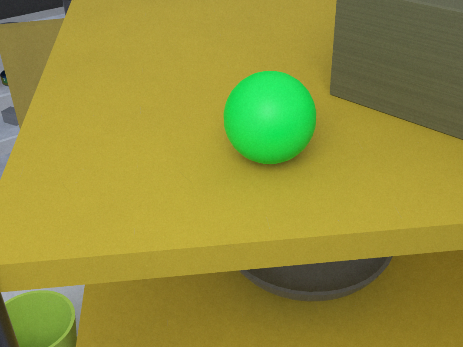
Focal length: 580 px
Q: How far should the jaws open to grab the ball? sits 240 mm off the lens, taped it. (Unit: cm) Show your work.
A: Depth = 24.0 cm (your figure)
Endpoints: (236, 150), (302, 84)
Span in the image = sqrt((302 - 236)**2 + (150 - 84)**2) = 93 px
Physical span = depth * span in the image / focal length = 24.0 * 93 / 580 = 3.8 cm
